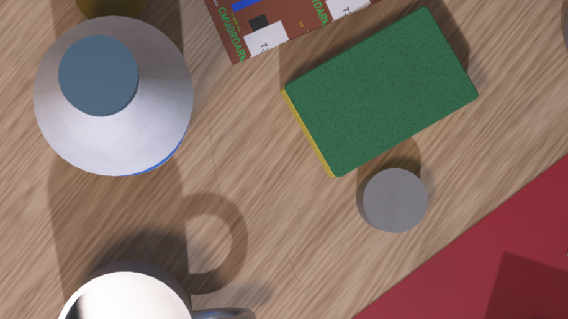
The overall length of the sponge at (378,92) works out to 10.3 centimetres.
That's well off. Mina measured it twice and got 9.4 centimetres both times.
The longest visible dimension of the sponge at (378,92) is 9.4 centimetres.
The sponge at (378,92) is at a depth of 64.6 centimetres.
